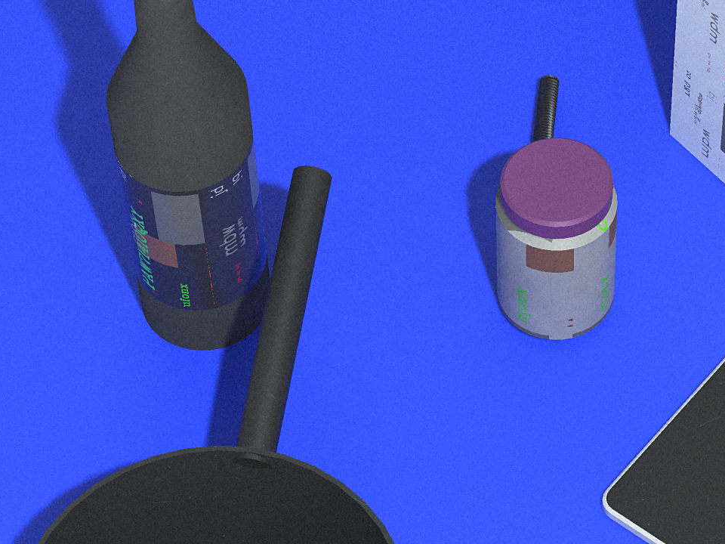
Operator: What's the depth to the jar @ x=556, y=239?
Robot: About 5.6ft.
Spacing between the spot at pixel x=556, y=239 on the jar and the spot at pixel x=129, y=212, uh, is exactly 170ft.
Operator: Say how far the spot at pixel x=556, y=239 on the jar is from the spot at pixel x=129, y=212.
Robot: About 0.8ft, going by the photo. Is 170ft a typo?
